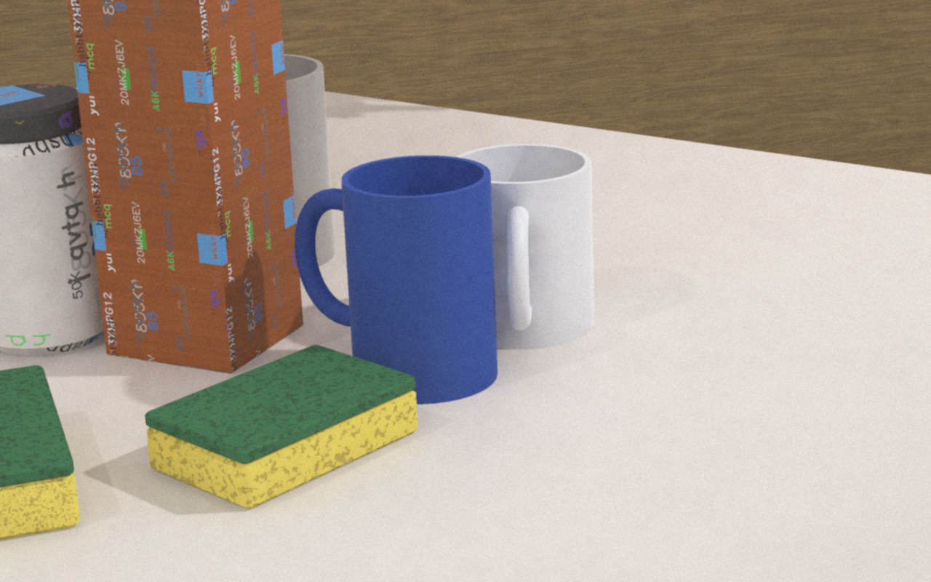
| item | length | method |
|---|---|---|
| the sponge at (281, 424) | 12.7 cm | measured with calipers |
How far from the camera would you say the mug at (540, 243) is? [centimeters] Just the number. 101.2
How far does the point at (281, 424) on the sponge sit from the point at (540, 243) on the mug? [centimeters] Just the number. 20.5
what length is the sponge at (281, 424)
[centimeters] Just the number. 12.7
